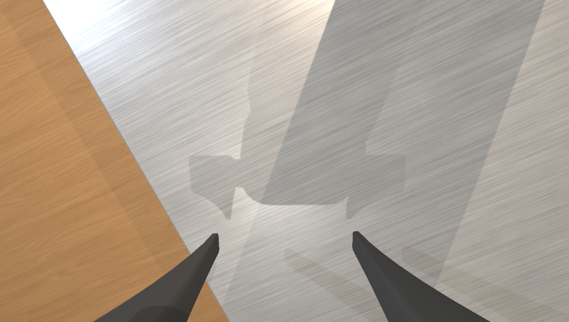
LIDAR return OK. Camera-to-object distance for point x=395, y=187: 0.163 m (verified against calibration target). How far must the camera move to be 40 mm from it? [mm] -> 123 mm
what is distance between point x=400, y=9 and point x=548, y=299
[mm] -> 214 mm
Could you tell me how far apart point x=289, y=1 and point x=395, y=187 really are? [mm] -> 126 mm
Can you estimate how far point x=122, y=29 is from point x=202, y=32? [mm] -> 46 mm
